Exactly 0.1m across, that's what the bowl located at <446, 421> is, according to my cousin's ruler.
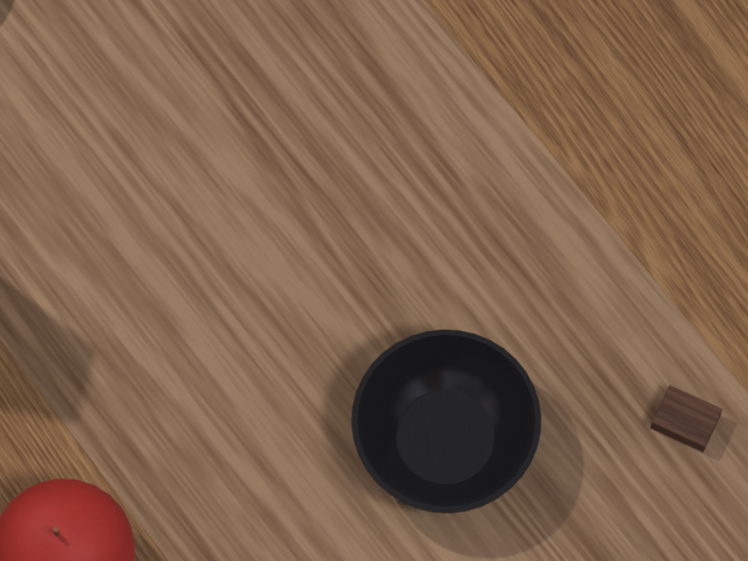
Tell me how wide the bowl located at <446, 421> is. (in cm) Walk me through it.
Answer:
True size = 10.0 cm (given)
So the width is 10.0 cm.
